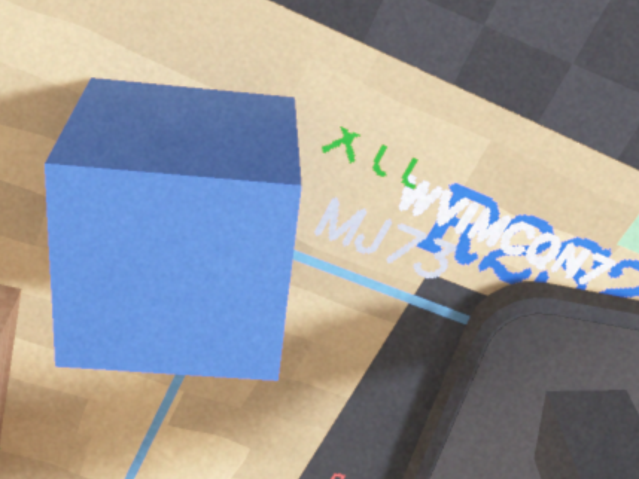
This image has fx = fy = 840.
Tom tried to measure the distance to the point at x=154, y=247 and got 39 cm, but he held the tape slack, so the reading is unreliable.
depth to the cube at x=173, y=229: 10 cm.
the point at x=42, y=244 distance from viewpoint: 13.3 cm.
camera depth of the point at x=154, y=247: 10.1 cm.
